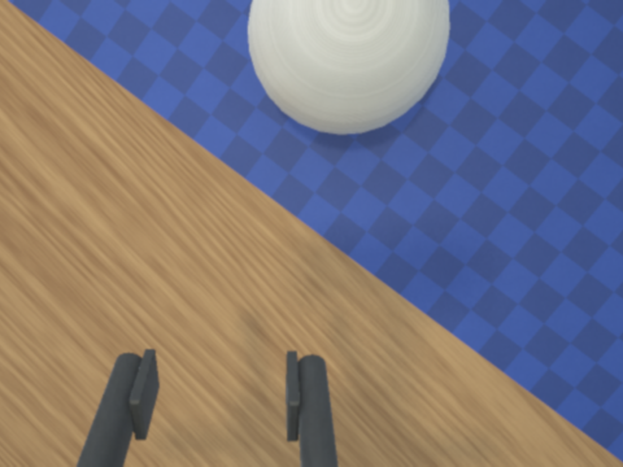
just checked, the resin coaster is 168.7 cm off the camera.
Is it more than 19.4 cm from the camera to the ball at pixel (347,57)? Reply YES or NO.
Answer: NO.
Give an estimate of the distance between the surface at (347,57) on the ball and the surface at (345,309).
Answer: 11.5 cm.
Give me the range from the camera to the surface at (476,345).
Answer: 23.9 cm.
